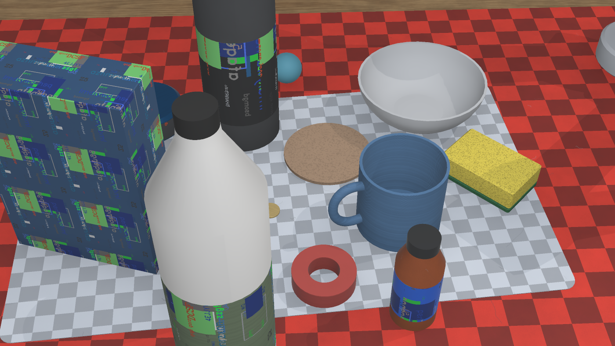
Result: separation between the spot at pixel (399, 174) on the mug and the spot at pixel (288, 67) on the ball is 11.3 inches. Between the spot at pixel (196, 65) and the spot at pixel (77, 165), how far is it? 18.6 inches.
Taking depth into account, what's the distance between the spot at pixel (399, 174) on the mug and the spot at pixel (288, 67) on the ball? 11.3 inches.
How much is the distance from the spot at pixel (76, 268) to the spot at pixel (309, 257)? 12 inches.
